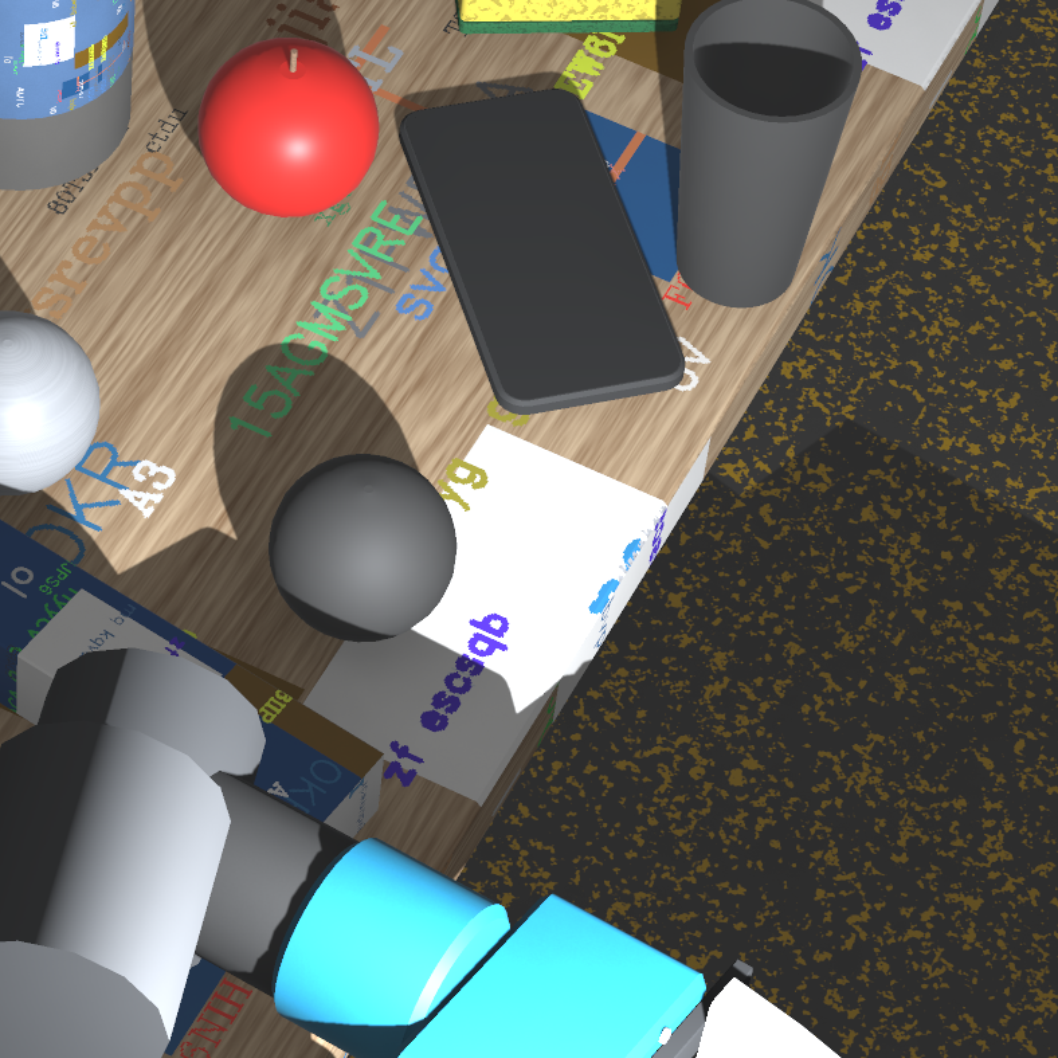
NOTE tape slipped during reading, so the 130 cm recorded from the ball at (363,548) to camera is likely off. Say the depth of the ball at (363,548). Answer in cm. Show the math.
True size ≈ 6.5 cm
Opposite edges: (269, 547), (455, 547)
Apparent size = 455 − 269 = 186 px
Focal length ≈ 5030 px
Distance = focal length × true size ÷ apparent size = 5030 × 6.5 ÷ 186 = 175.8 cm
